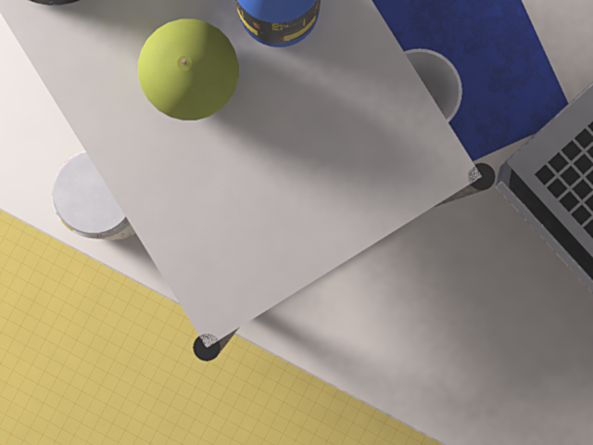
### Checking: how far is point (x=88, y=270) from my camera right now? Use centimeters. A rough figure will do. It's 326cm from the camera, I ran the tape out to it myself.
Based on your figure, 326cm.

